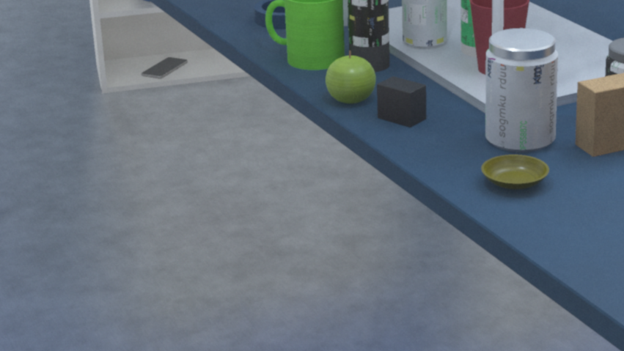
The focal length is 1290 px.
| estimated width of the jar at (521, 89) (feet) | 0.3 |
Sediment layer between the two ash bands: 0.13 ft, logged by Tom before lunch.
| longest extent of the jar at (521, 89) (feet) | 0.5 |
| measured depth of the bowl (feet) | 5.1 |
